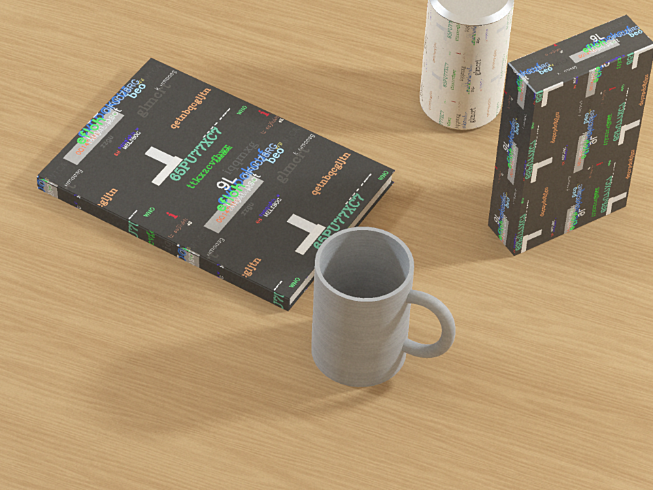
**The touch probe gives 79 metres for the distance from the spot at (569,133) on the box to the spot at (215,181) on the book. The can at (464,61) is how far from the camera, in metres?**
1.84 metres

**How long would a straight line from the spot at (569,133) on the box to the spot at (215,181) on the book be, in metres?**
That 79 metres doesn't fit this picture. I'd estimate 0.28 metres.

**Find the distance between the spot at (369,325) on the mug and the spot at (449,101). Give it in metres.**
0.27 metres

